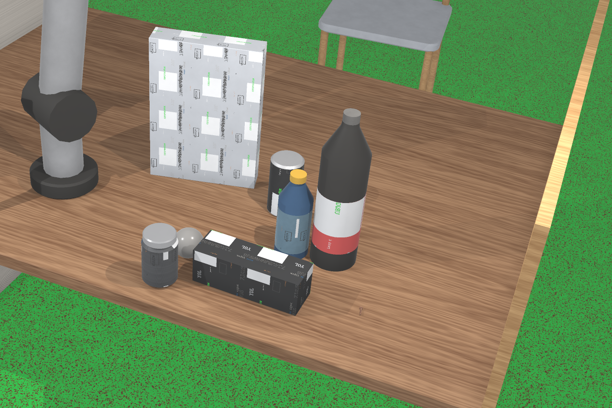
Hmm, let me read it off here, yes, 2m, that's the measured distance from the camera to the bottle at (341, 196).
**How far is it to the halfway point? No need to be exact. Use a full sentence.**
That would be 1m.

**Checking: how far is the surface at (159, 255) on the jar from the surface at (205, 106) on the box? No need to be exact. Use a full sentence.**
As the crow flies, the surface at (159, 255) on the jar to the surface at (205, 106) on the box is 0.5m.

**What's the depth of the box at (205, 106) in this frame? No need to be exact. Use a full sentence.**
Relative to the camera, the box at (205, 106) sits at a depth of 2.3m.

